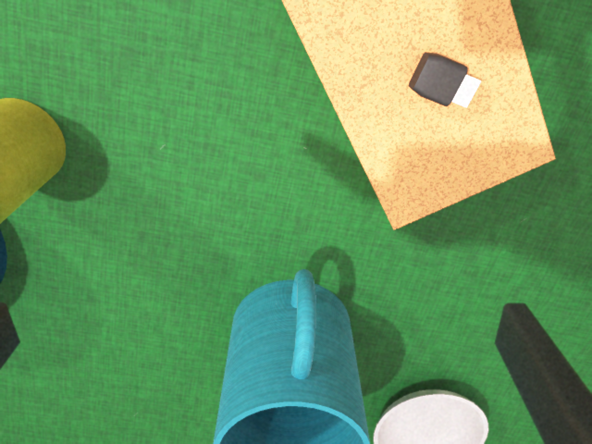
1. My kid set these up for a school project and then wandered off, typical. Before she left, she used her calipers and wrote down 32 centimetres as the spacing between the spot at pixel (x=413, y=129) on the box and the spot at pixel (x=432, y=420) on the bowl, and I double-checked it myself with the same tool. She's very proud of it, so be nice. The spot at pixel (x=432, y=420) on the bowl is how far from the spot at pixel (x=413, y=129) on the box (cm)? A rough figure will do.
32 centimetres
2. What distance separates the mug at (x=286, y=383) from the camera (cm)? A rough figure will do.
32 centimetres
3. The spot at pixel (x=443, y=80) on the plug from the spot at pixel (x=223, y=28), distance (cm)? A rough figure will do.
15 centimetres
